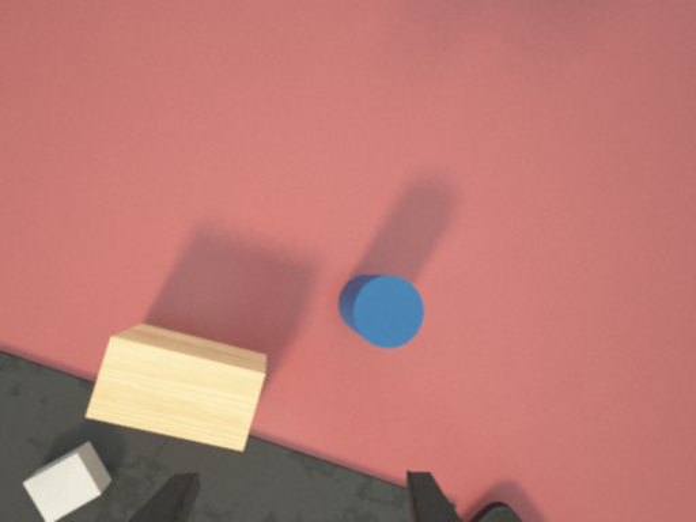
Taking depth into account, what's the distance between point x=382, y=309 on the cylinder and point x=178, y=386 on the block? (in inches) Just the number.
3.4
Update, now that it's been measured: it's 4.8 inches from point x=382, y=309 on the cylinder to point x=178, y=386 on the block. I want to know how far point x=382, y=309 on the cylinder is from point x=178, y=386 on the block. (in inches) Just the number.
4.8
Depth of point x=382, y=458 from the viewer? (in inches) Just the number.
12.7
